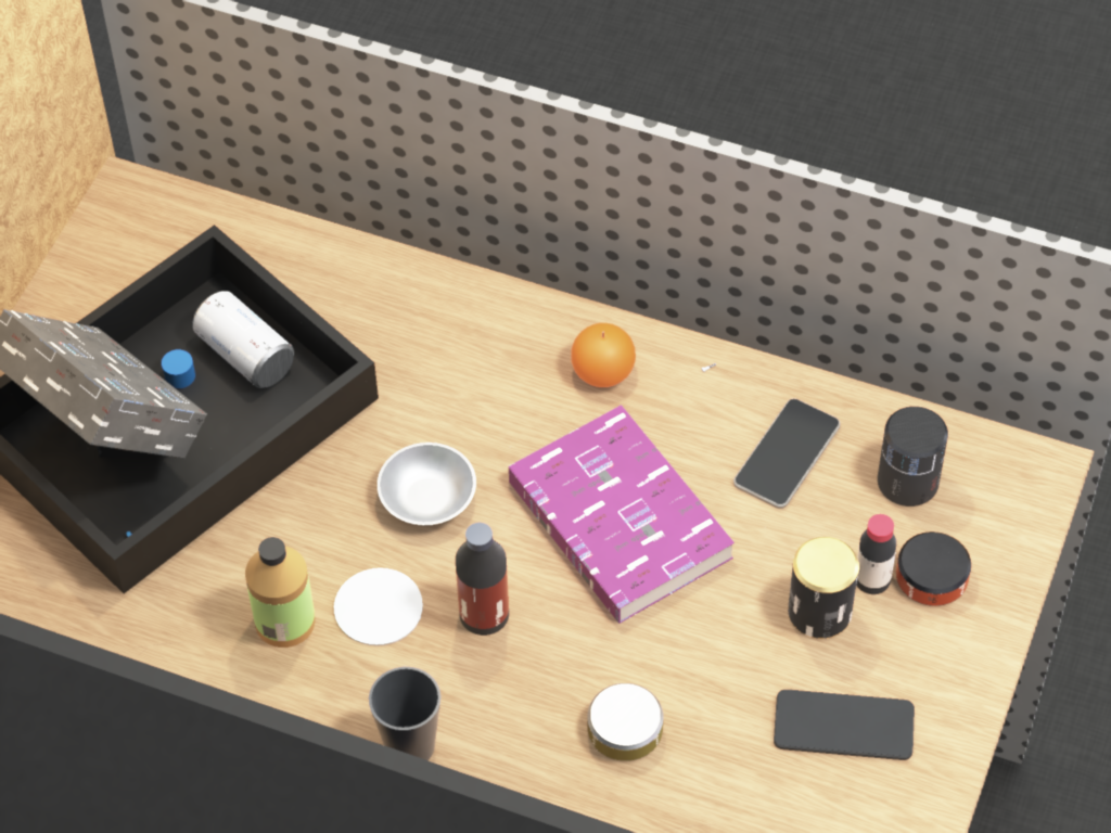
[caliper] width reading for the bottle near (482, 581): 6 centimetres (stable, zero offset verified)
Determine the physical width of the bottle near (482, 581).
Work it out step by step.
Physical size ~ 6.0 cm (as stated)
Answer: 6.0 cm
